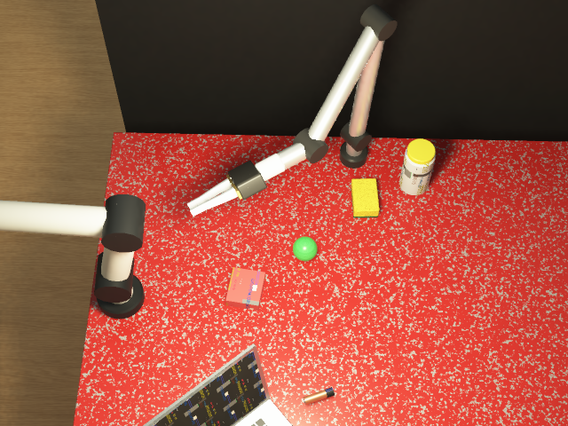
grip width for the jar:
0.07m
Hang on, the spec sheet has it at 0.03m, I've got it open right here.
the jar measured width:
0.03m
